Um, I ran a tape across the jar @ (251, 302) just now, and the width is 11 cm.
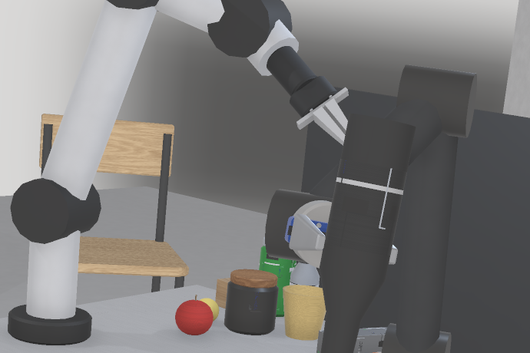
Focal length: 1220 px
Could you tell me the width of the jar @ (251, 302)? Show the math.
True size ≈ 11.0 cm, as given
No estimate is needed, so the answer is 11.0 cm.
